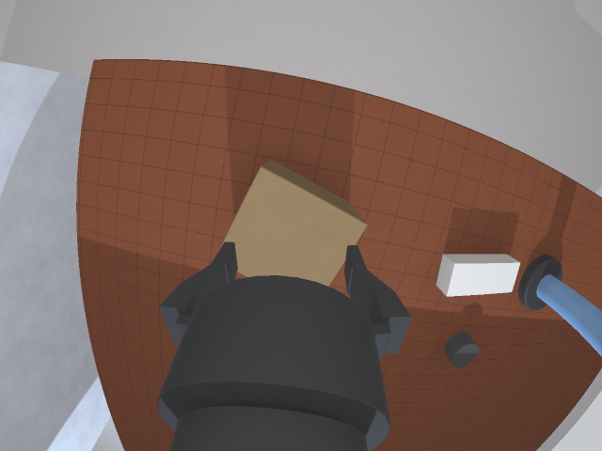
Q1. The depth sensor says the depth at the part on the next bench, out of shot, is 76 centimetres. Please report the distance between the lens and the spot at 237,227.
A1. Close to 23.2 centimetres.

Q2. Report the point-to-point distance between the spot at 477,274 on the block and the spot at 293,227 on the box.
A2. It's about 24.4 centimetres.

